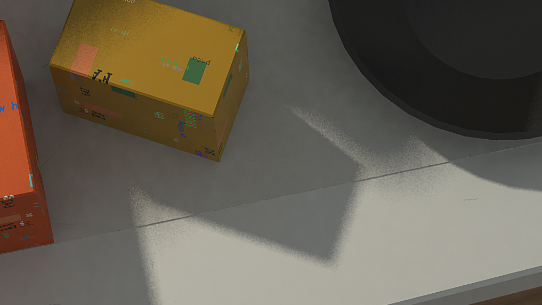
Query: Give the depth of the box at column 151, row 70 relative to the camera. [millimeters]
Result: 991
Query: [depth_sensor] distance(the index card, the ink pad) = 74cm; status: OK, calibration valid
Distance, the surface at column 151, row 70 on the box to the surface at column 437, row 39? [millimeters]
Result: 129
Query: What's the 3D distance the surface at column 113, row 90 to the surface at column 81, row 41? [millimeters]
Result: 22
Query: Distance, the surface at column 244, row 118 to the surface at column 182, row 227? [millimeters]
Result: 51
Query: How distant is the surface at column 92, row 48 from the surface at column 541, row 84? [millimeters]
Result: 183
